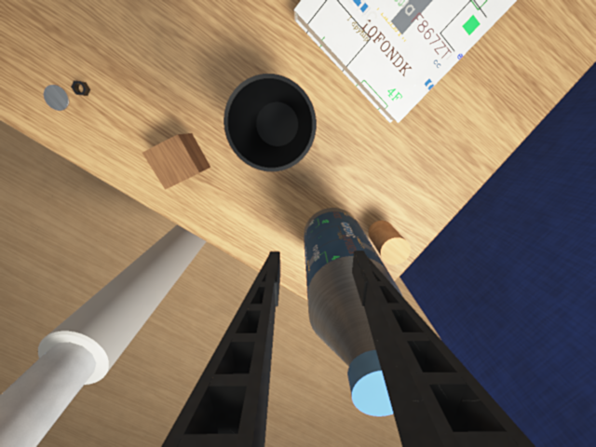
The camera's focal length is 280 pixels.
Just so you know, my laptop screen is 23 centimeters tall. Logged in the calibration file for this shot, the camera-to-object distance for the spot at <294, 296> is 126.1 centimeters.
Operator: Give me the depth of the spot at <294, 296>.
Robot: 126.1 centimeters
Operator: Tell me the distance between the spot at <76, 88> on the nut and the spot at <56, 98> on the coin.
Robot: about 2.7 centimeters
